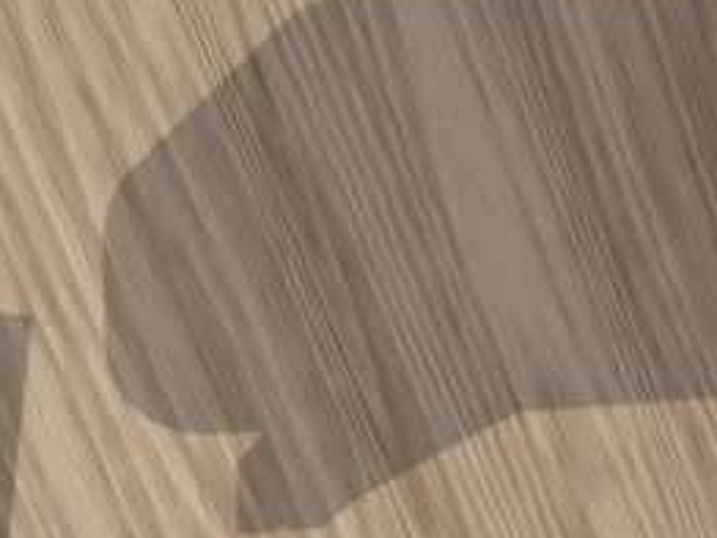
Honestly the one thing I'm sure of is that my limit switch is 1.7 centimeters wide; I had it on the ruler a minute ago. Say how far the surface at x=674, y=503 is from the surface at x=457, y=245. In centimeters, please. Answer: approx 7 centimeters
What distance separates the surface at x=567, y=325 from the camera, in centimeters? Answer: 14.3 centimeters, roughly.
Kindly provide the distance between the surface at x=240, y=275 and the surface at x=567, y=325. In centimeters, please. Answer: They're about 6.6 centimeters apart.
